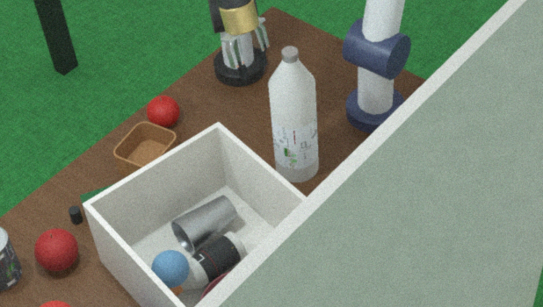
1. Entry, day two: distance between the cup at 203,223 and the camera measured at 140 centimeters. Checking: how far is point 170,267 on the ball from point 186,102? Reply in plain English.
The direct distance between point 170,267 on the ball and point 186,102 works out to 43.3 centimeters.
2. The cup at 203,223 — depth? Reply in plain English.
The distance between the lens and the cup at 203,223 is 140 centimeters.
